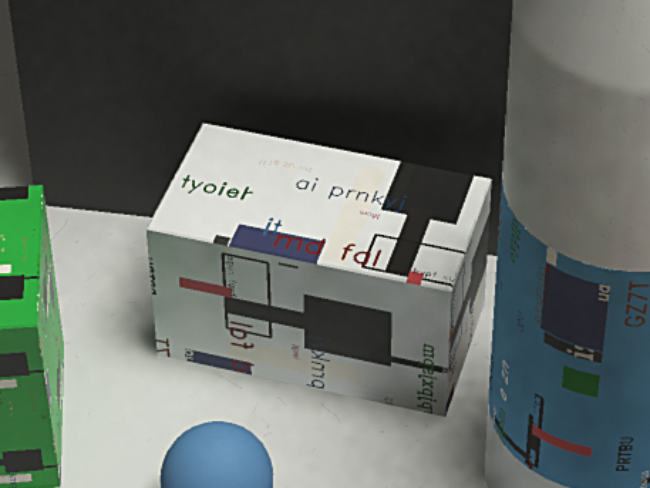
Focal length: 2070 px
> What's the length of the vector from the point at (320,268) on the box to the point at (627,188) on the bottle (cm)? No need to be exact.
Approx. 18 centimeters.
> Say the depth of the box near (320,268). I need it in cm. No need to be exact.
Approx. 81 centimeters.
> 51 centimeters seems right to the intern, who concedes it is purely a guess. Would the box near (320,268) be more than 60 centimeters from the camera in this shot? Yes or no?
Yes.
